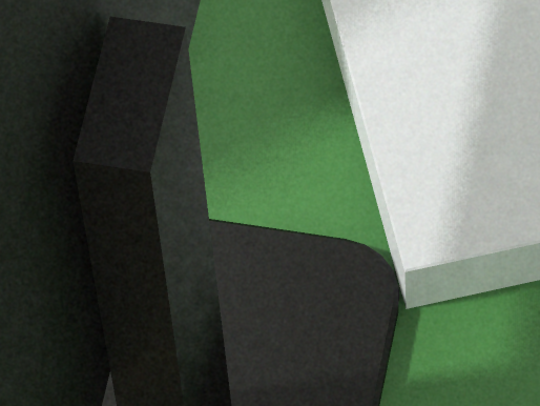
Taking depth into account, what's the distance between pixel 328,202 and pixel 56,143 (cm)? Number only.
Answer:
34.7
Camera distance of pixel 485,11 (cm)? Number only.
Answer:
152.6
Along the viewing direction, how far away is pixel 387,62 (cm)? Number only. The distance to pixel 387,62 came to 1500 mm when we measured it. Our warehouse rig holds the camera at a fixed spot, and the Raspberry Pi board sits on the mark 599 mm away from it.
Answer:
150
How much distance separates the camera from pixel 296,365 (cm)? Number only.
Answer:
145.8
